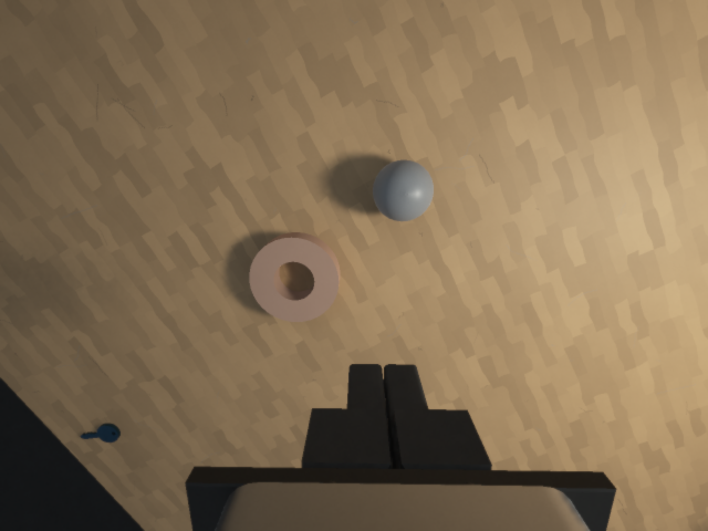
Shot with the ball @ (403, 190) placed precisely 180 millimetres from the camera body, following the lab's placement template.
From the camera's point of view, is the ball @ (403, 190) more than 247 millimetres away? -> no
